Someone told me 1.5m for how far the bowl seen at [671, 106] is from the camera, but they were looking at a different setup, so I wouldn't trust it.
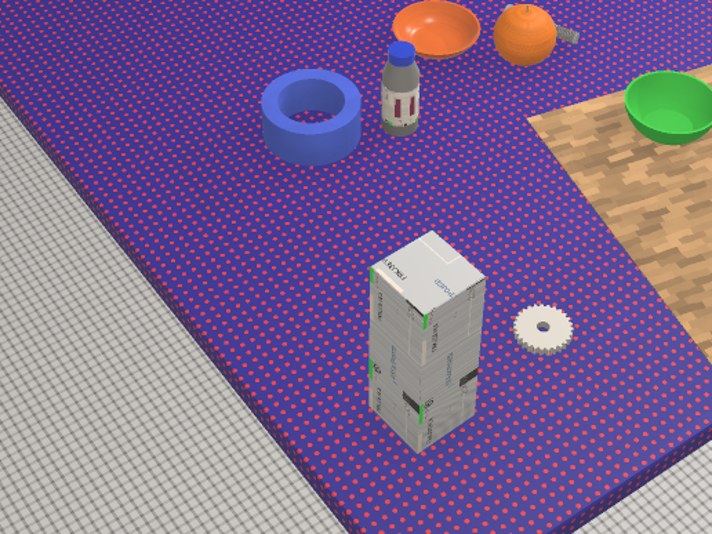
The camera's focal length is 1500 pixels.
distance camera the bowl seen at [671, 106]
1.75m.

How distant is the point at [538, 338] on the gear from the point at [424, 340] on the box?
0.24m.

